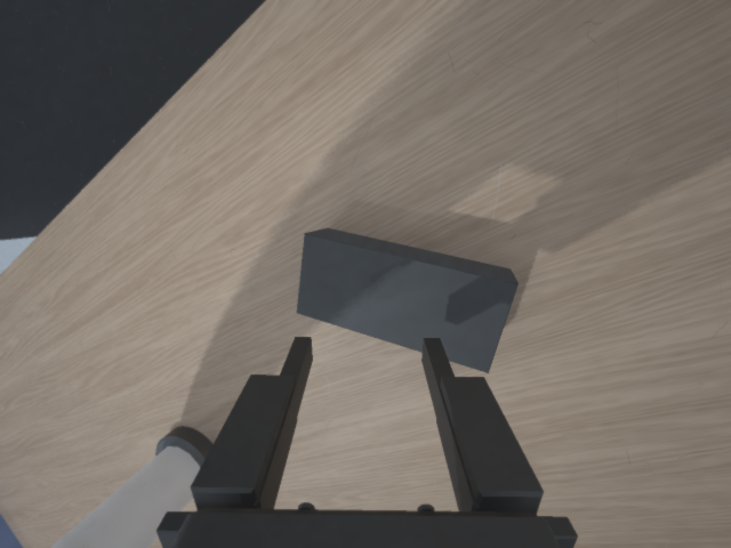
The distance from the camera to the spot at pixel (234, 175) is 27 centimetres.
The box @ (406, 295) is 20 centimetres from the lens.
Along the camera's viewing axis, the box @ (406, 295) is 20 centimetres out.
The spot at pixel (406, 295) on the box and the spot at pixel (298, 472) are 25.8 centimetres apart.
